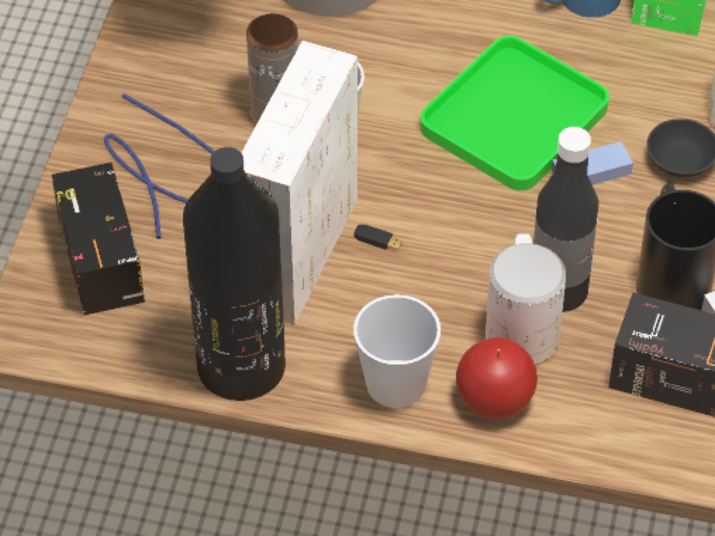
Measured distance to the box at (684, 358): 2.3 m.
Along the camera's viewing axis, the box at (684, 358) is 2.3 m out.
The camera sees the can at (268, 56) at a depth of 2.5 m.
